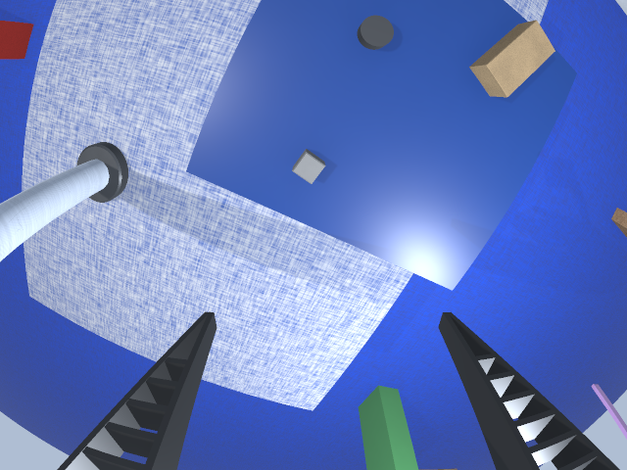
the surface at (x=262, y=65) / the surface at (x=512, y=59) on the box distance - 32.1cm.
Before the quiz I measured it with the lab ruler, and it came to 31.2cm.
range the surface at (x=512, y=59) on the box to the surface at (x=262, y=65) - 31.2cm.
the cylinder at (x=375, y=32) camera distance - 30cm.
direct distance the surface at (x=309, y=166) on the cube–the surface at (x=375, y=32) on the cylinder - 18cm.
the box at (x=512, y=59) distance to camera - 28.8cm.
